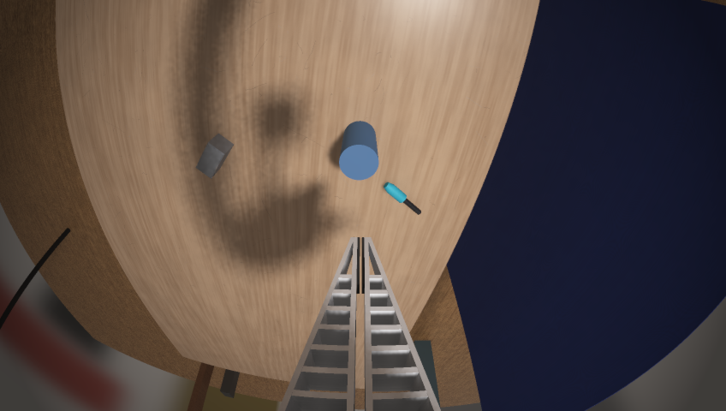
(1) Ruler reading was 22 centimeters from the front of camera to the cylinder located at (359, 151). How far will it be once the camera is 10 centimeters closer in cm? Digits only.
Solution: 12
